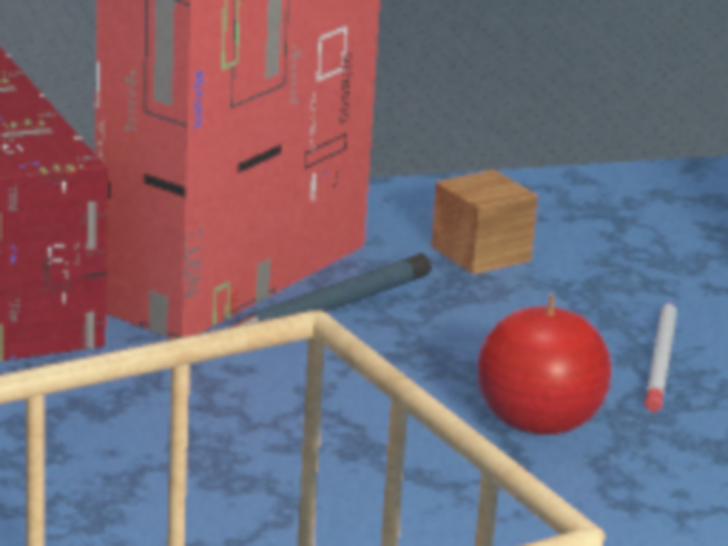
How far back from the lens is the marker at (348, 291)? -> 50.3 inches
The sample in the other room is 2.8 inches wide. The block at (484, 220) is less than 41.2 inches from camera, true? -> no
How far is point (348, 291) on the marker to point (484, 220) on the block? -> 3.5 inches
